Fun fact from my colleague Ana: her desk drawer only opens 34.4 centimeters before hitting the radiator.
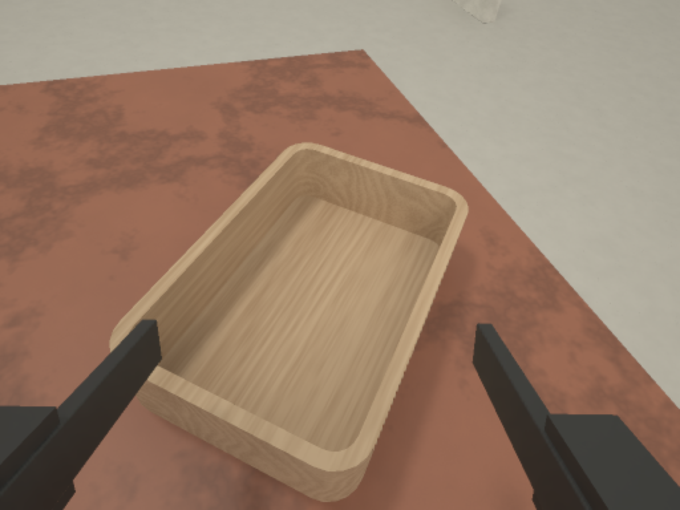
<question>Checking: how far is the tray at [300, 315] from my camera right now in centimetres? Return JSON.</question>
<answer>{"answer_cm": 26.8}</answer>
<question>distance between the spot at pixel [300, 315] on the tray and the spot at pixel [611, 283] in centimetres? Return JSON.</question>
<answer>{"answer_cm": 123.1}</answer>
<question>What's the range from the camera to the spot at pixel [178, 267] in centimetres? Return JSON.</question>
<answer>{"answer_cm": 23.2}</answer>
